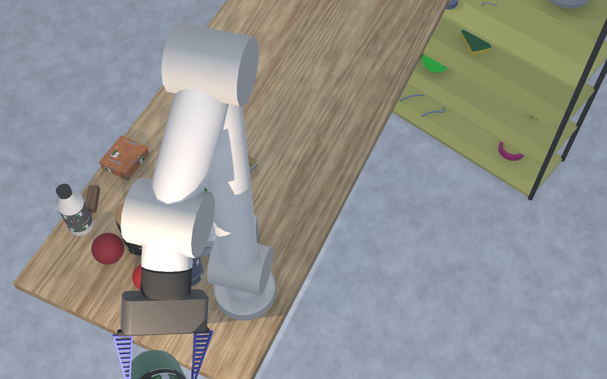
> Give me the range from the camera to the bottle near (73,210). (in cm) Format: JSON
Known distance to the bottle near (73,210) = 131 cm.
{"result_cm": 131}
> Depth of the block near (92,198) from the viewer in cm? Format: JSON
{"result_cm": 141}
